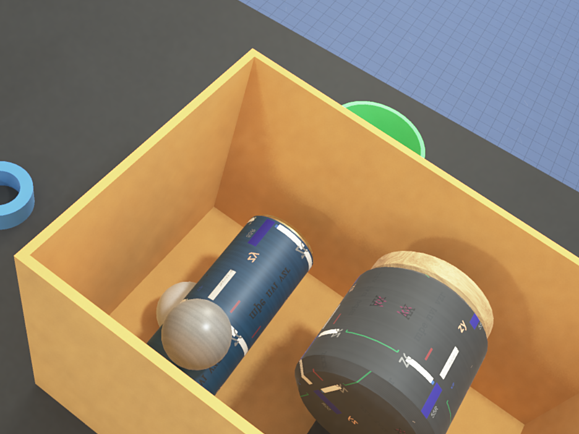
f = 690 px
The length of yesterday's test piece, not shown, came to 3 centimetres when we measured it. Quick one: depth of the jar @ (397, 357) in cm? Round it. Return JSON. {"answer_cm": 35}
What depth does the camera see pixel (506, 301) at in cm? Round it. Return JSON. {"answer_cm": 45}
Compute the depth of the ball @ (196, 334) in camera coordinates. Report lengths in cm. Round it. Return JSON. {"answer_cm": 37}
